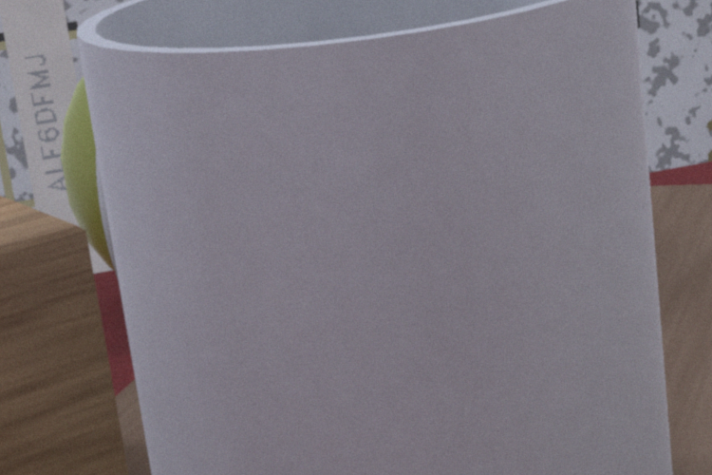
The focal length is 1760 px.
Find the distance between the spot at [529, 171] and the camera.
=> 258 millimeters
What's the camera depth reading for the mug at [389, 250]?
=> 255 millimeters
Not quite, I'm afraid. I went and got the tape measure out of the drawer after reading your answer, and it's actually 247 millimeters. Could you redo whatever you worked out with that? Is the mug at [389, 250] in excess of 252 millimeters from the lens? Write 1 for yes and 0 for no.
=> 0
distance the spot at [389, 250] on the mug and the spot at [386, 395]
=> 22 millimeters
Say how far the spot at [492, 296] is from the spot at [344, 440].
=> 30 millimeters
